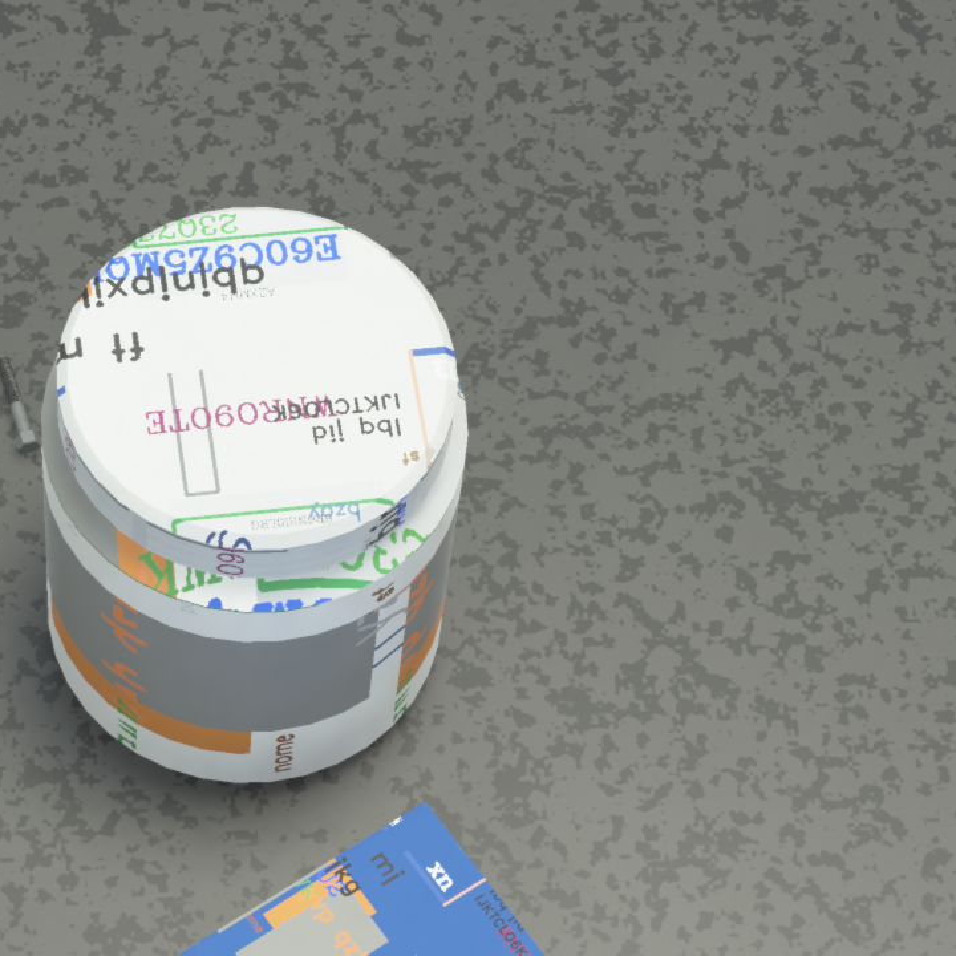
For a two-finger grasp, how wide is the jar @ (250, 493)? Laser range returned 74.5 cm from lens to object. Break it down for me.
Distance from the camera ≈ 74.5 cm (from the question)
Endpoints: (44, 495), (458, 495)
Size in the image = 458 - 44 = 414 px
Focal length ≈ 3960 px
True size = distance from the camera * size in the image / focal length = 74.5 * 414 / 3960 = 7.8 cm
